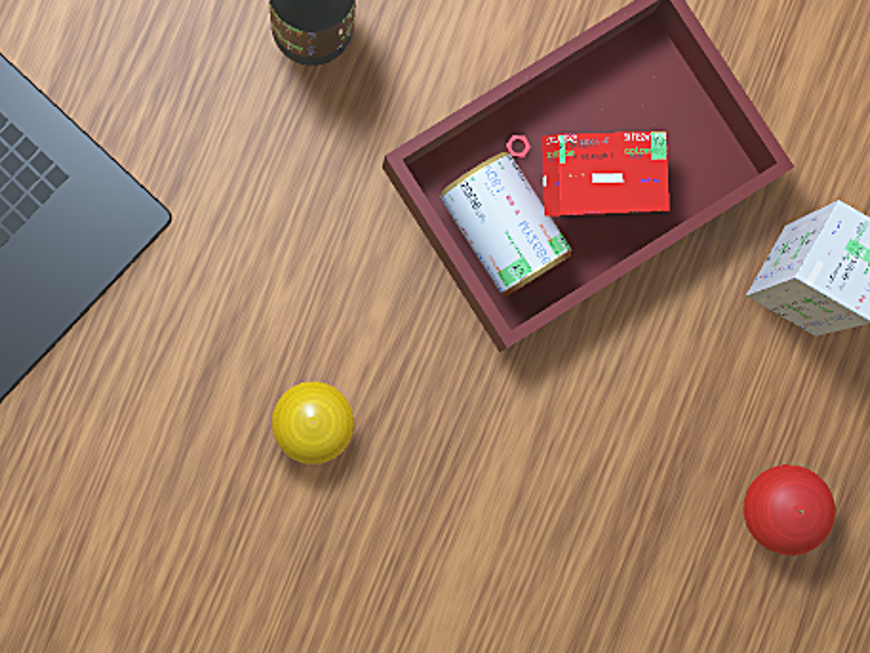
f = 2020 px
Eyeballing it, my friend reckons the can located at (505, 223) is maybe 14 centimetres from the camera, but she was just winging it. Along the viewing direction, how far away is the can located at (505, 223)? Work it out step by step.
True span ≈ 7.0 cm
Opposite edges: (471, 244), (539, 201)
Span in pixels = sqrt((539 - 471)^2 + (244 - 201)^2) = 80 px
Depth = focal length * true span / span in pixels = 2020 * 7.0 / 80 = 176.8 cm
